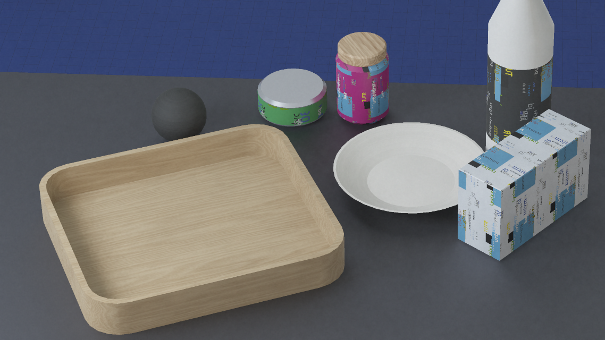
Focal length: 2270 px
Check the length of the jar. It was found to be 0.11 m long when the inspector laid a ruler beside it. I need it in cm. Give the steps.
Actual span = 11.0 cm (from the question)
There's nothing to calculate: the length is 11.0 cm.
